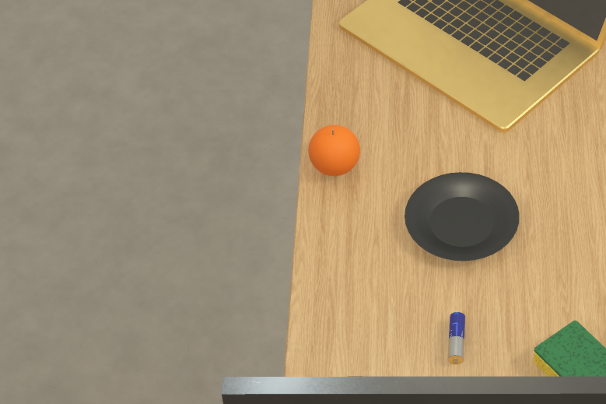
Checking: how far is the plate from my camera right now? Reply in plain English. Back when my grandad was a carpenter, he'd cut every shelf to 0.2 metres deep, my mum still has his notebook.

I'd say 2.22 metres.

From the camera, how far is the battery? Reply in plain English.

About 2.06 metres from the camera.

